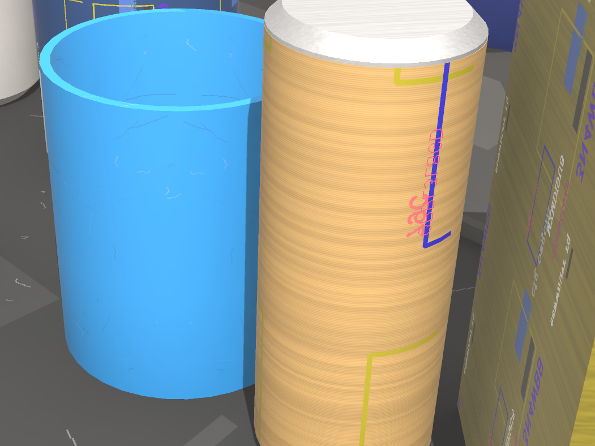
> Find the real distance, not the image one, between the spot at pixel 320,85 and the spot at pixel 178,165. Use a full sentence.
The straight-line distance between the spot at pixel 320,85 and the spot at pixel 178,165 is 6.5 centimetres.
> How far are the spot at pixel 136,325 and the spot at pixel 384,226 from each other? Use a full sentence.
A straight line from the spot at pixel 136,325 to the spot at pixel 384,226 would be 10 centimetres long.
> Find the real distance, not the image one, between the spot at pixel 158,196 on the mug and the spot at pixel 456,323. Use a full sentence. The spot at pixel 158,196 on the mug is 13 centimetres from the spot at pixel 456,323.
Measured in 3D, the distance from the spot at pixel 158,196 on the mug to the spot at pixel 456,323 is 13 centimetres.
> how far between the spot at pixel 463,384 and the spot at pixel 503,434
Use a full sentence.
The straight-line distance between the spot at pixel 463,384 and the spot at pixel 503,434 is 5.6 centimetres.
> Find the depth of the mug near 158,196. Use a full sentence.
The scene depth at the mug near 158,196 is 28.4 centimetres.
